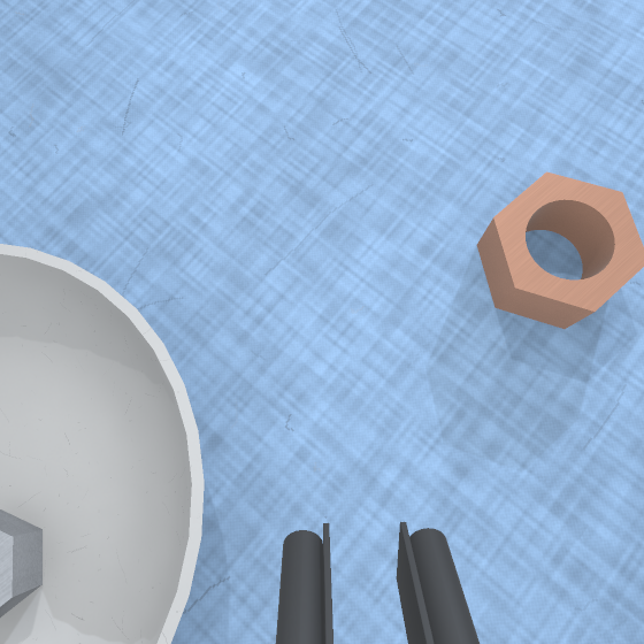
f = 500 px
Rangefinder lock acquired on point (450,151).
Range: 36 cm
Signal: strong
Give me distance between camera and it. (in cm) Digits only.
36

